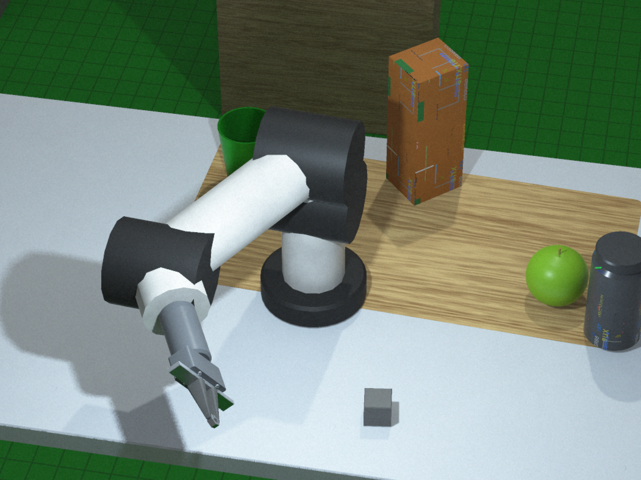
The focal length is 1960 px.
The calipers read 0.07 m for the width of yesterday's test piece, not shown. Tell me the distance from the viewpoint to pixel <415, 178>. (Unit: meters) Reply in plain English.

In camera coordinates, pixel <415, 178> has a depth of 2.59 m.

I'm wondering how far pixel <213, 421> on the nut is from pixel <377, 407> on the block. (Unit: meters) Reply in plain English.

The distance from pixel <377, 407> on the block to pixel <213, 421> on the nut is 0.27 m.

